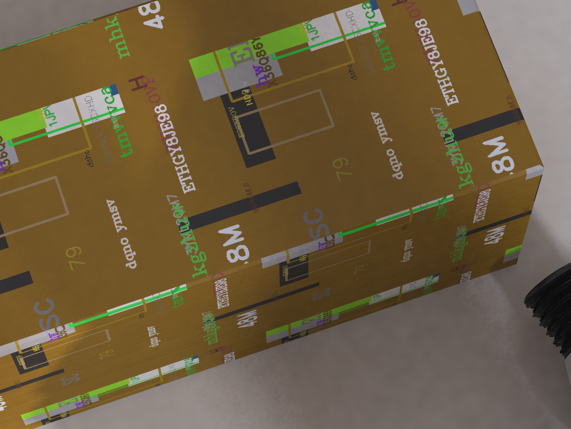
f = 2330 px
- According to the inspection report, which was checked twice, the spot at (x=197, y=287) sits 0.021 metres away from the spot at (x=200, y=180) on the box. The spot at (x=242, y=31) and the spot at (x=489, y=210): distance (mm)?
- 61 millimetres
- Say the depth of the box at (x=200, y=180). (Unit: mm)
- 452 millimetres
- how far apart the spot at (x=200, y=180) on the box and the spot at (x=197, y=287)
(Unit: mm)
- 21 millimetres
